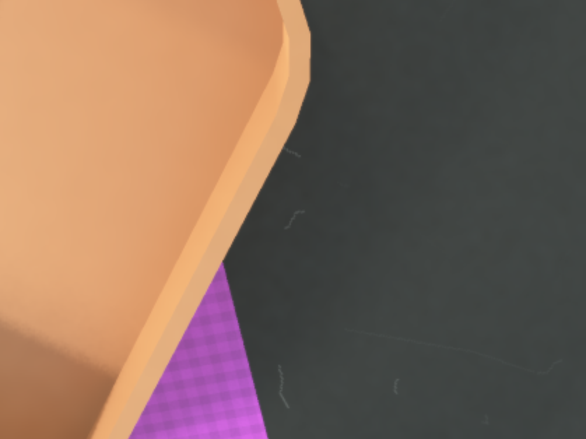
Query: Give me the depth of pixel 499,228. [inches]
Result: 12.5
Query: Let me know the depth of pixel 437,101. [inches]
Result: 11.9
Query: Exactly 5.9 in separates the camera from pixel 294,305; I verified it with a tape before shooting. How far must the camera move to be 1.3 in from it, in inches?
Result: 4.6
